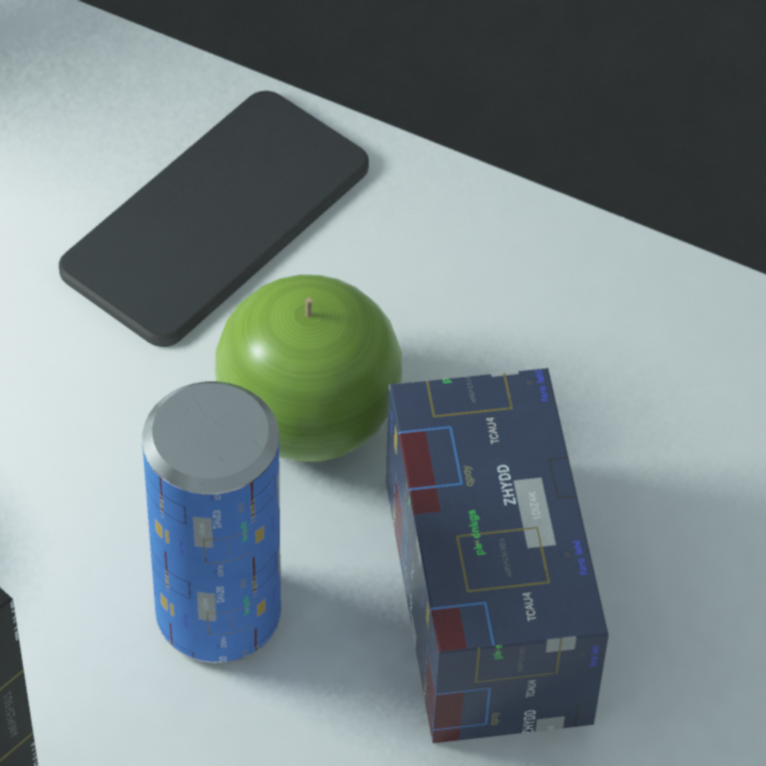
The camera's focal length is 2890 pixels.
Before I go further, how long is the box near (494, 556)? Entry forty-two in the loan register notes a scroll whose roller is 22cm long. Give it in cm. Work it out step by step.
Depth ≈ 119.2 cm
Endpoints: (464, 376), (527, 731)
Span in pixels = √((527 - 464)² + (731 - 376)²) = 361 px
Physical span = depth × span in pixels / focal length = 119.2 × 361 / 2890 = 14.9 cm
